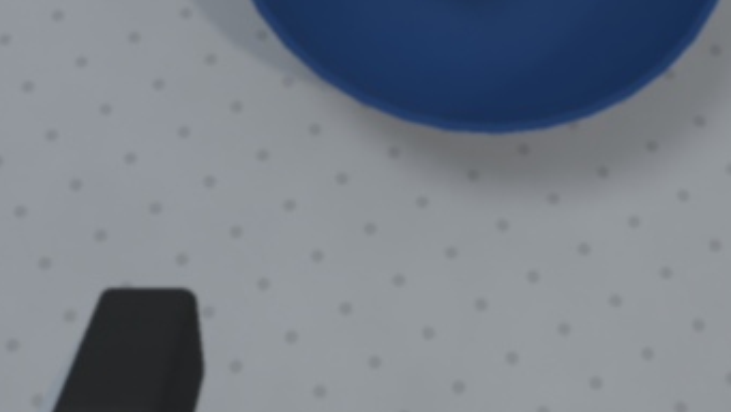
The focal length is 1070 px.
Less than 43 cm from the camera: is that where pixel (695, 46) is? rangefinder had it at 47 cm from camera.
No.
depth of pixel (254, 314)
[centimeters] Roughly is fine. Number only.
43
